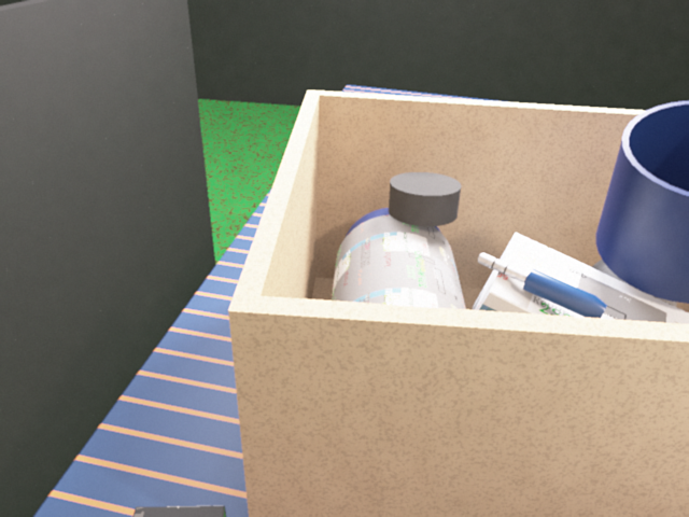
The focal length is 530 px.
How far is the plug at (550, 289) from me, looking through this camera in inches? 11.2 in
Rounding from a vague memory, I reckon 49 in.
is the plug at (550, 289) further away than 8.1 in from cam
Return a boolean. true
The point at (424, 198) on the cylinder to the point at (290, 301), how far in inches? 7 in
